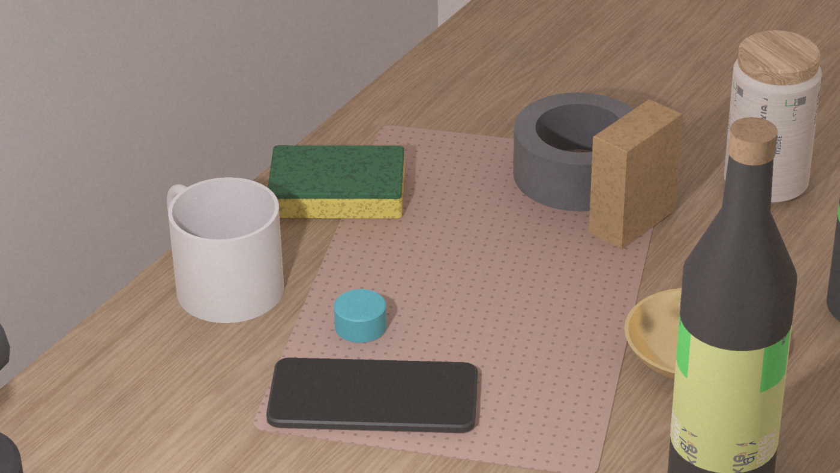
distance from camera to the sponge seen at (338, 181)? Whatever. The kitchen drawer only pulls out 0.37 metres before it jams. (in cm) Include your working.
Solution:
Real span ≈ 11.5 cm
Endpoints: (268, 181), (403, 181)
Span in the image = 403 − 268 = 135 px
Focal length ≈ 2070 px
Distance from the camera = focal length × real span / span in the image = 2070 × 11.5 / 135 = 176.3 cm
